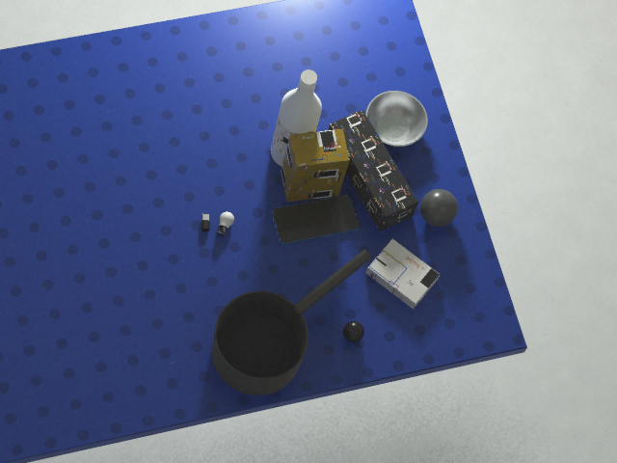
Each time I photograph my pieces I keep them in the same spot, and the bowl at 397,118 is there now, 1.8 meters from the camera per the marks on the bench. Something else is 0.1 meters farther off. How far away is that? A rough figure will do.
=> 1.9 meters
